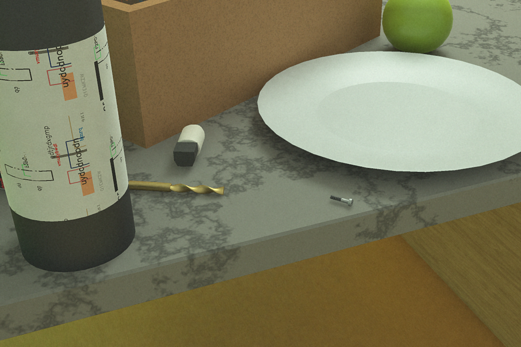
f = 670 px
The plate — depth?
63.5 centimeters
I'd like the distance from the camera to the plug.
54.7 centimeters
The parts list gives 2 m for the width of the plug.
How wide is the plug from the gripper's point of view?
I think there's been a mix-up: it looks like 2 centimeters, not 2 m.
